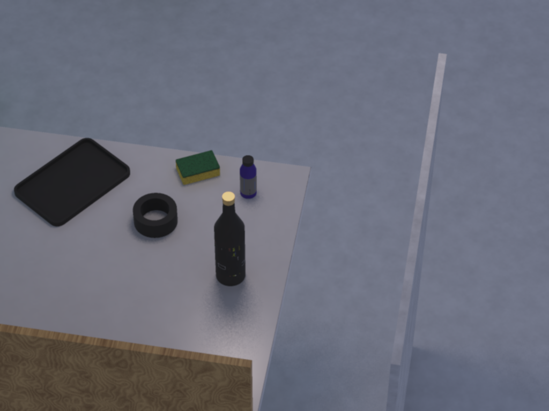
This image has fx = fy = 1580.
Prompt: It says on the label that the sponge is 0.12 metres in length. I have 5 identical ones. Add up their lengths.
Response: That comes to 0.6 metres.

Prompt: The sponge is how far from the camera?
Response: 4.6 metres.

